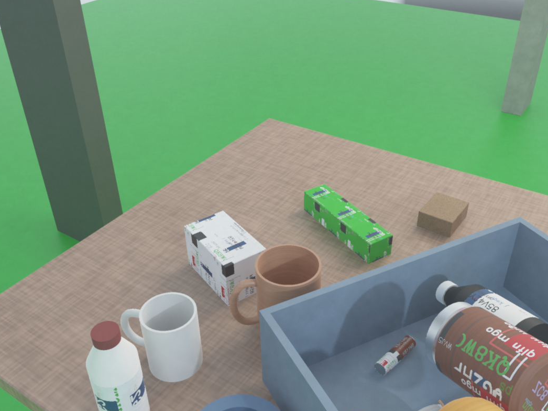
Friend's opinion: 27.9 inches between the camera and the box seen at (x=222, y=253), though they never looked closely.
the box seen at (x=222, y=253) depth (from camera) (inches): 32.5
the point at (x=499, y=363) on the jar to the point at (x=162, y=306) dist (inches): 16.1
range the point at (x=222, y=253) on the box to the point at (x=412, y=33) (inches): 156.4
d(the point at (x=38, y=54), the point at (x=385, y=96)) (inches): 83.3
